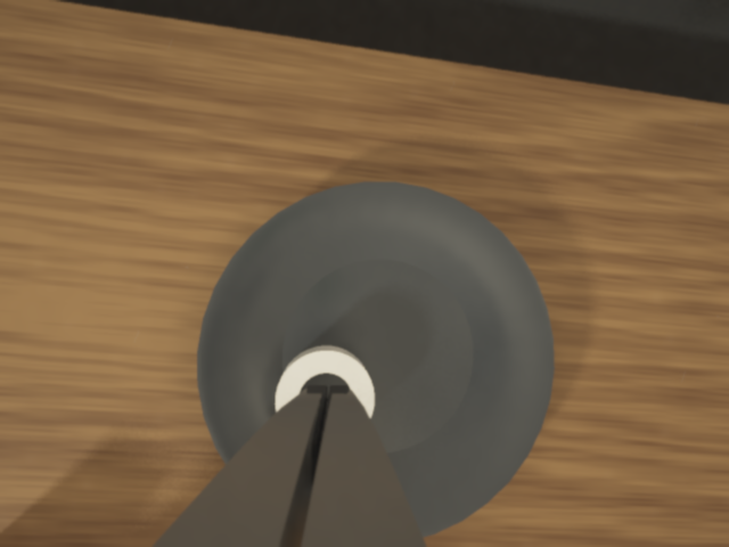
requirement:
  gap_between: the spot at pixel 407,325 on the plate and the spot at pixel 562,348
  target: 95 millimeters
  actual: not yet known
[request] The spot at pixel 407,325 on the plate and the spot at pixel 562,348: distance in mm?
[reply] 112 millimeters
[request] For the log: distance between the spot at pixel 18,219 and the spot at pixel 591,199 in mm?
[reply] 375 millimeters
